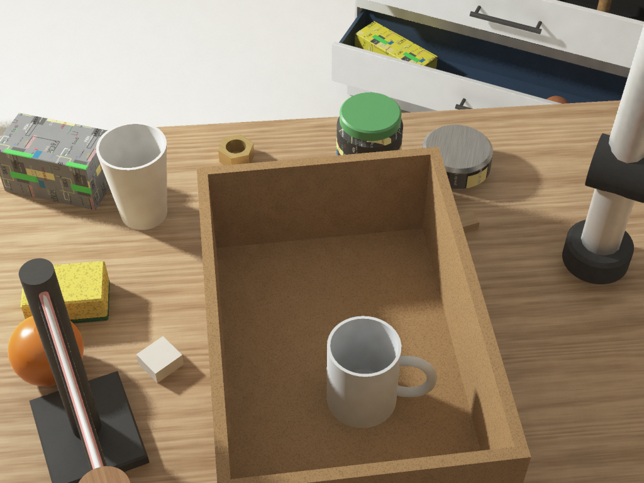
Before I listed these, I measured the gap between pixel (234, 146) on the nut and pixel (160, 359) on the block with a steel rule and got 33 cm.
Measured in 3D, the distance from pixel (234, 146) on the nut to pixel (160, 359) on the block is 33 cm.
